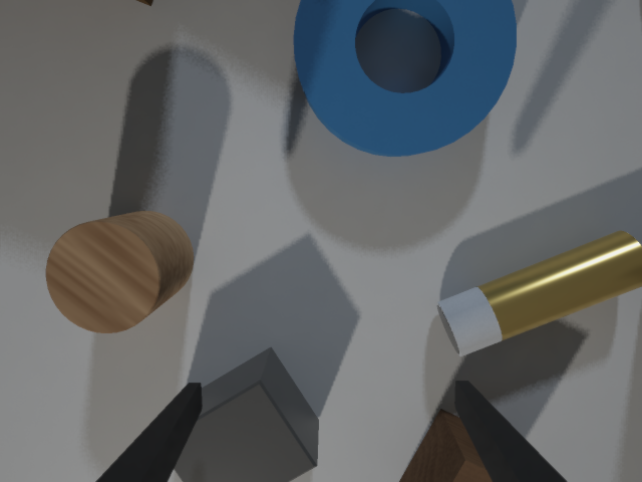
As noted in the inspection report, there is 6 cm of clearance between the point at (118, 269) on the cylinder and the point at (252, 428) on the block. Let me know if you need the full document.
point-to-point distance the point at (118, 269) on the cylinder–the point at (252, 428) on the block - 6 cm
